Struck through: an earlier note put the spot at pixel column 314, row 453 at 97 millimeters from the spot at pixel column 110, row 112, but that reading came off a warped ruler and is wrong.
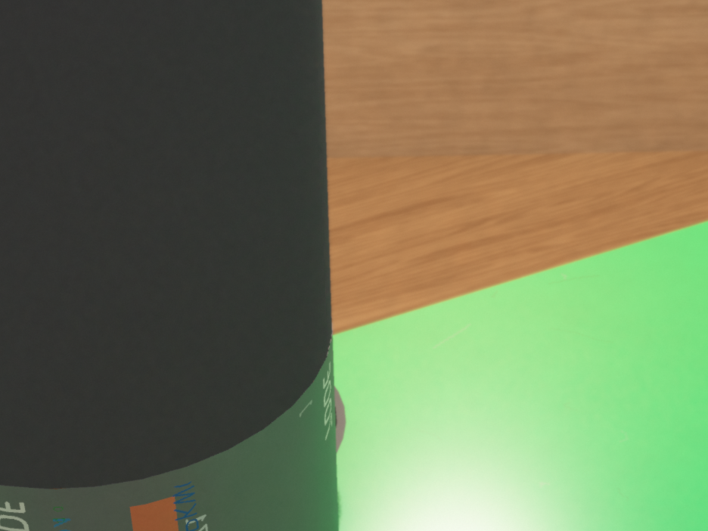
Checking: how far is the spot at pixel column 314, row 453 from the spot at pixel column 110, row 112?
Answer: 89 millimeters
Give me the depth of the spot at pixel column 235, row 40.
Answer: 193 millimeters
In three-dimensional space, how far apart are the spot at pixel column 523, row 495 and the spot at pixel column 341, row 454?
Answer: 63 millimeters
